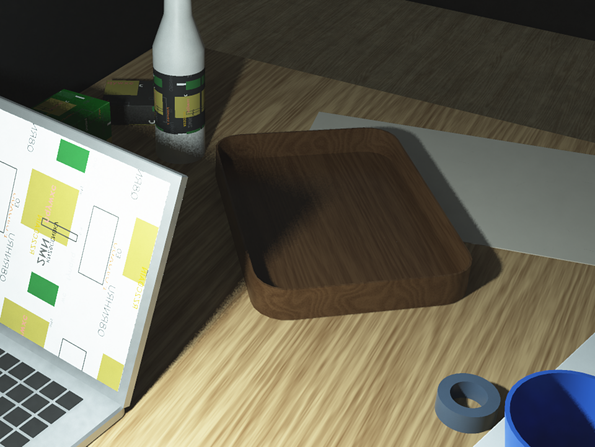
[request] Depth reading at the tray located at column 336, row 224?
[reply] 102 centimeters
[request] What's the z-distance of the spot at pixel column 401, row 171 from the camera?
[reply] 111.2 centimeters
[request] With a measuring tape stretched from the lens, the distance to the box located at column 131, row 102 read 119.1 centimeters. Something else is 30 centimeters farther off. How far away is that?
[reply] 149.1 centimeters
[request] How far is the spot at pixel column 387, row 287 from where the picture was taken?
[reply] 88.9 centimeters
